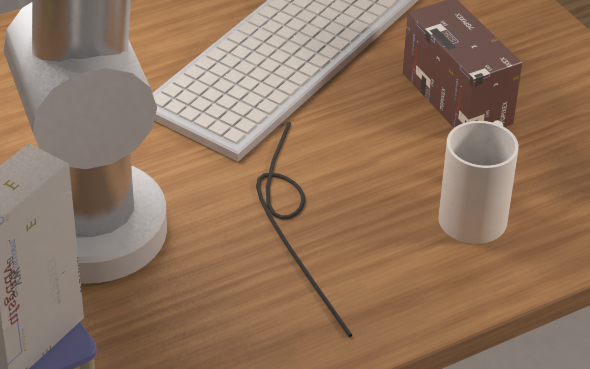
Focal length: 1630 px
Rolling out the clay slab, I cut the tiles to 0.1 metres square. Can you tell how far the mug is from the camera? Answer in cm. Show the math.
Physical span ≈ 11.8 cm
Opposite edges: (471, 243), (485, 121)
Span in pixels = √((485 − 471)² + (243 − 121)²) = 123 px
Distance from the camera = focal length × physical span / span in pixels = 1630 × 11.8 / 123 = 156.4 cm
